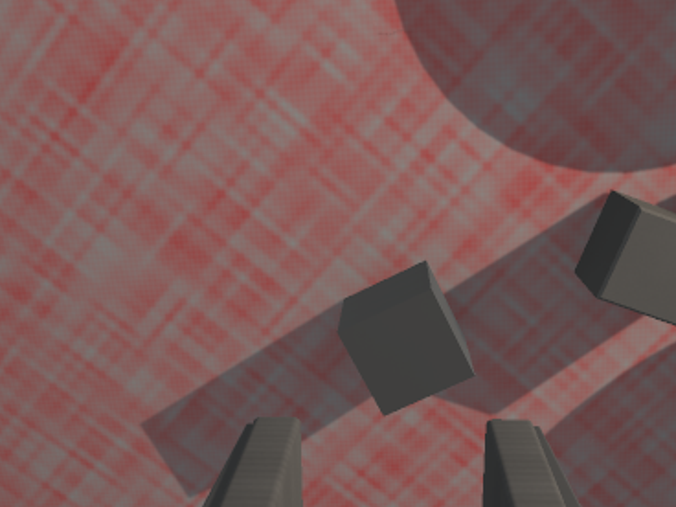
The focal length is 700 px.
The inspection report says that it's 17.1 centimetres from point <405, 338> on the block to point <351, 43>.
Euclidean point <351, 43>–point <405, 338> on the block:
17.1 centimetres
